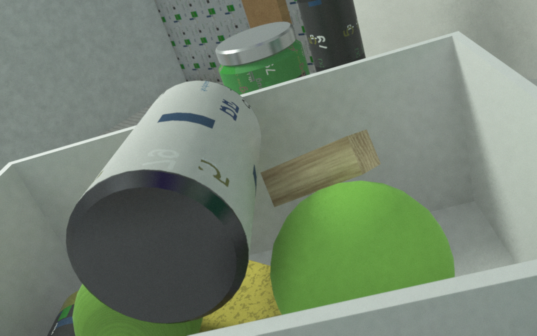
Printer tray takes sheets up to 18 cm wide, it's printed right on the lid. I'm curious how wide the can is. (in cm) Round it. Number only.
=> 6
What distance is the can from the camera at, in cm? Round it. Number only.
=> 17
